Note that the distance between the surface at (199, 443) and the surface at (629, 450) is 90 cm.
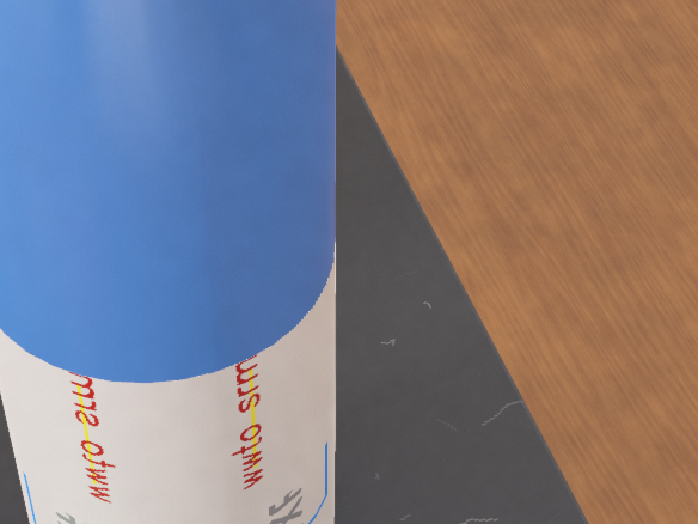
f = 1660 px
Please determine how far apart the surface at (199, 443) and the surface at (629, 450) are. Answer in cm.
90
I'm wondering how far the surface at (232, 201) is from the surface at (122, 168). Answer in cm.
2.5
